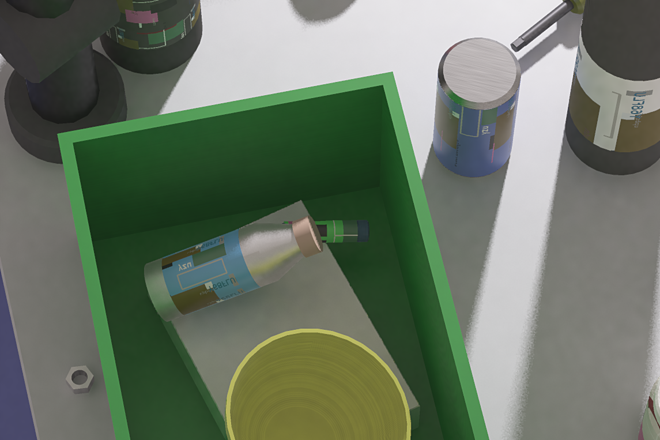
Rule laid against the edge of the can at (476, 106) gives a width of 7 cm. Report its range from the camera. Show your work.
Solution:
Actual size ~ 7.0 cm (from the question)
Endpoints: (435, 104), (517, 110)
Apparent size = sqrt((517 - 435)**2 + (110 - 104)**2) = 82 px
Focal length ~ 2540 px
Depth = focal length * actual size / apparent size = 2540 * 7.0 / 82 = 216.8 cm
